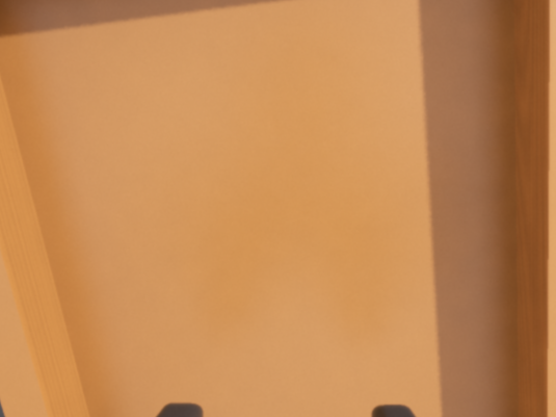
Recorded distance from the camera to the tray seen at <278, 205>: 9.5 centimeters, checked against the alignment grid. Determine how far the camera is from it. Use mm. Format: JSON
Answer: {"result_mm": 95}
